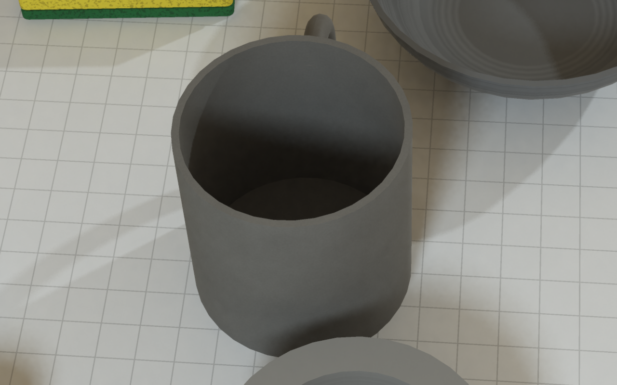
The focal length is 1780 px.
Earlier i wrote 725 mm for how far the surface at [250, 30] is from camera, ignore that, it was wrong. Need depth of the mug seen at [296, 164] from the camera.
764 mm from the camera.
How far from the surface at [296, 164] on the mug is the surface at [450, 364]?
Somewhere around 112 mm.
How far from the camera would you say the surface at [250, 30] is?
Somewhere near 827 mm.
